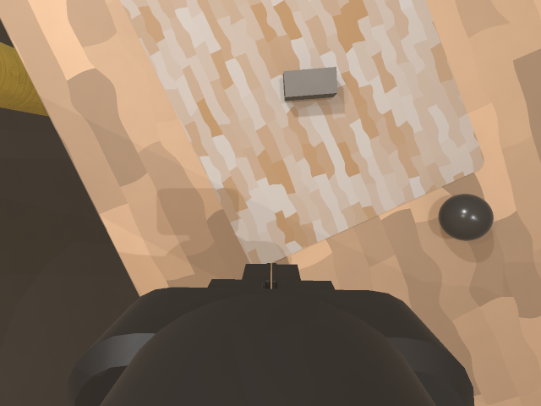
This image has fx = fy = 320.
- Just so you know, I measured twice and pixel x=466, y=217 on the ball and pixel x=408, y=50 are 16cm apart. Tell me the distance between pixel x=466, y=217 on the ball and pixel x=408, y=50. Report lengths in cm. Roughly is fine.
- 16cm.
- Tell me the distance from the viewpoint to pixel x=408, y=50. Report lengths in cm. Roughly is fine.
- 29cm.
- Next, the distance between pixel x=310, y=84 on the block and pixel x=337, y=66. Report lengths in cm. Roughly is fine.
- 4cm.
